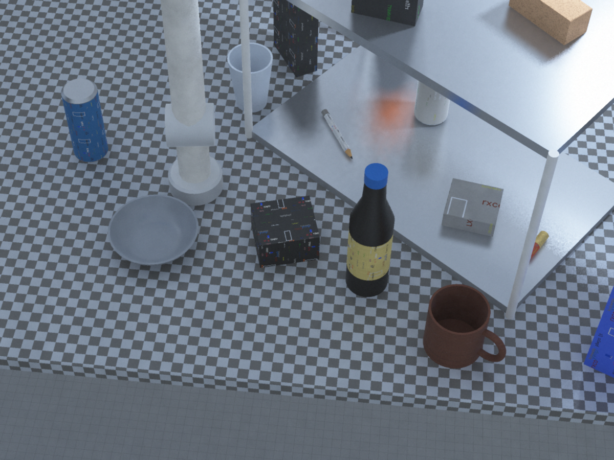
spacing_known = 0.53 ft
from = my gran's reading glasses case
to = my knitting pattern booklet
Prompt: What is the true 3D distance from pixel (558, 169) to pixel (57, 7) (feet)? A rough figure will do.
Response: 3 ft

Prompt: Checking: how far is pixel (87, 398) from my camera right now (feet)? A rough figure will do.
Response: 8 ft

